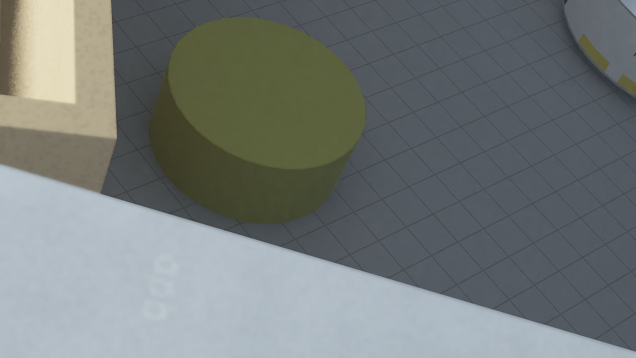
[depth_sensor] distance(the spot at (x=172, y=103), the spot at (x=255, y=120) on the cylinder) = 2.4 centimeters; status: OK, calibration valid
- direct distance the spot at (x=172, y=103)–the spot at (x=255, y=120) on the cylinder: 2.4 centimeters.
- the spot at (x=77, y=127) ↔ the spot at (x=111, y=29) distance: 2.6 centimeters.
